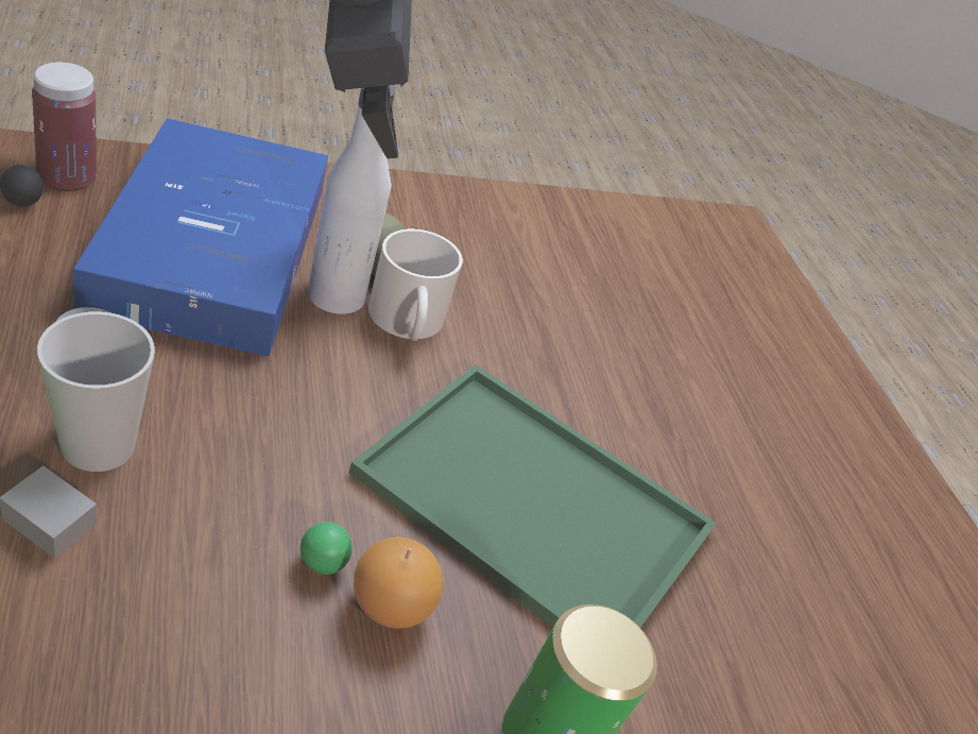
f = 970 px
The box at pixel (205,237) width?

19.3 cm.

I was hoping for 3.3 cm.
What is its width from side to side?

19.3 cm.

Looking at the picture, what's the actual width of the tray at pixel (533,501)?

26 cm.

